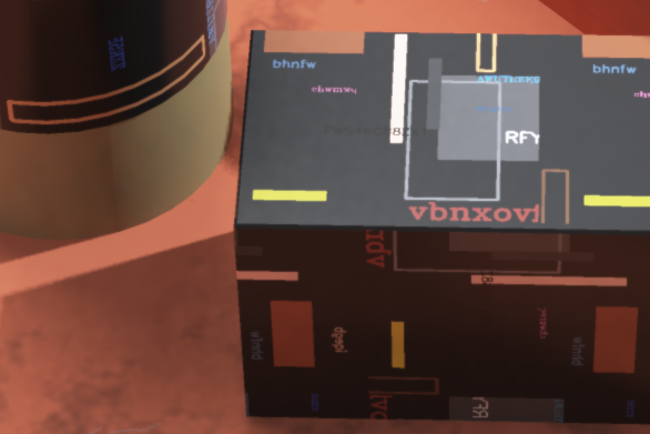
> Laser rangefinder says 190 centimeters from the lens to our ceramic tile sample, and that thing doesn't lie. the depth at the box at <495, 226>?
81.1 centimeters
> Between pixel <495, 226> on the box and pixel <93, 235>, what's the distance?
14 centimeters
